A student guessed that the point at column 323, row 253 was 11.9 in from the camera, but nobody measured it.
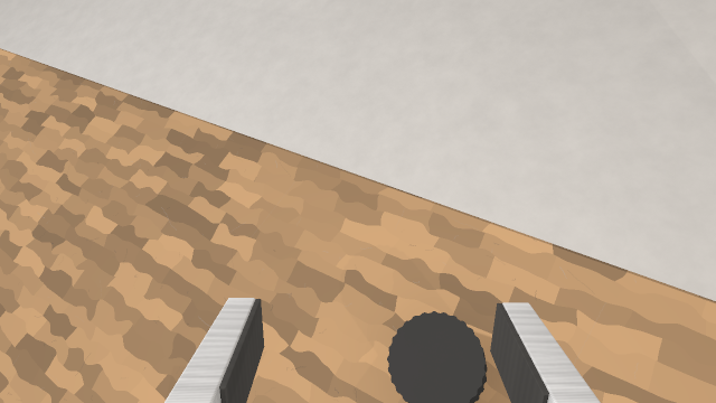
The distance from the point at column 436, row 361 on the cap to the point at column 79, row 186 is 12.2 in.
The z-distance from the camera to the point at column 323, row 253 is 10.4 in.
